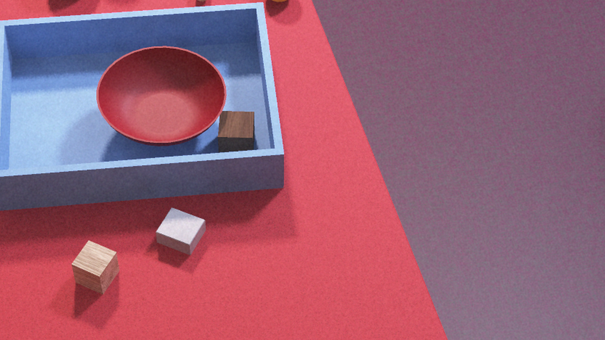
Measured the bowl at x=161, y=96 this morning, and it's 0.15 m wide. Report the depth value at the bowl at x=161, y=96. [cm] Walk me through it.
Actual size ≈ 15.0 cm (from the question)
Edges: (96, 96), (226, 96)
Apparent size = 226 - 96 = 130 px
Focal length ≈ 1260 px
Depth = focal length * actual size / apparent size = 1260 * 15.0 / 130 = 145.4 cm
